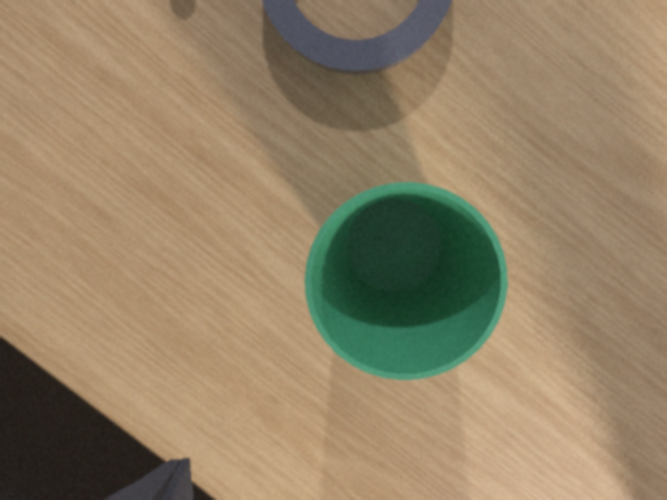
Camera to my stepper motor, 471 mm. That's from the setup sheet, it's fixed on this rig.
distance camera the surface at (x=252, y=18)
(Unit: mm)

380

